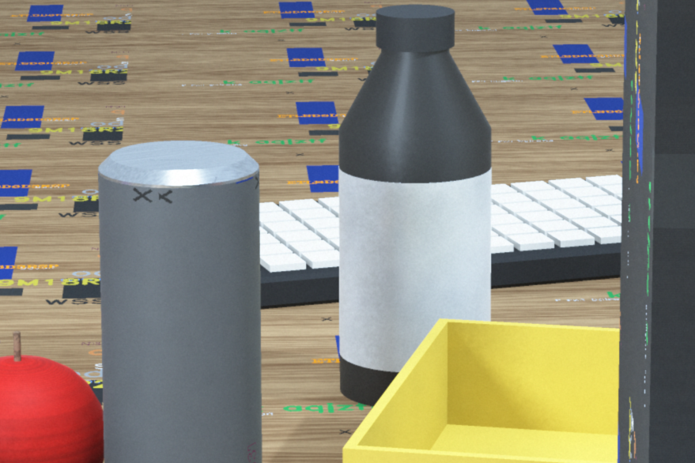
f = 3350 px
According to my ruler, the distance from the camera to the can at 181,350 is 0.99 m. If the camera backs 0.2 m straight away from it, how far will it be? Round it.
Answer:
1.19 m
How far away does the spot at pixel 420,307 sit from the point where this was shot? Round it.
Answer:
Roughly 1.15 m
